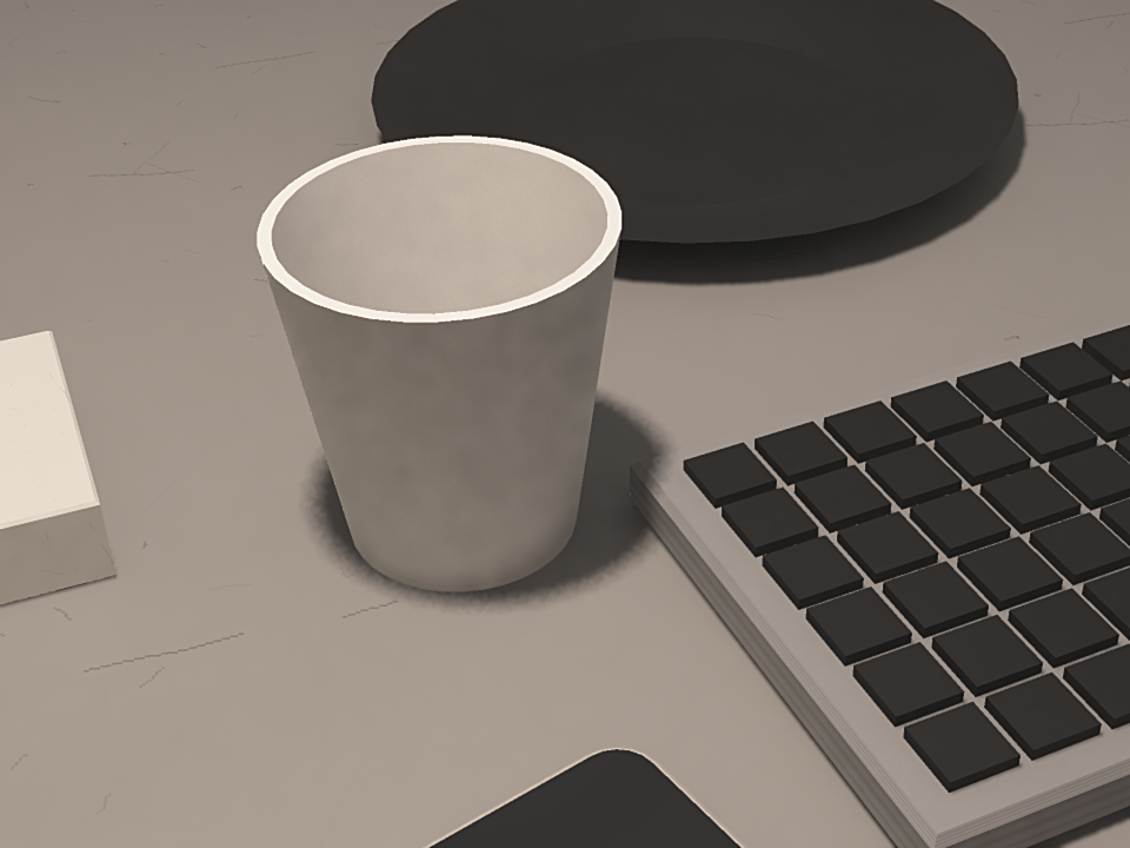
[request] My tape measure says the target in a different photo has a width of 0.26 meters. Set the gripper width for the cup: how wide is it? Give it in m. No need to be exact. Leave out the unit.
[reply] 0.07
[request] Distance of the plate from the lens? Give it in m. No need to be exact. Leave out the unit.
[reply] 0.6
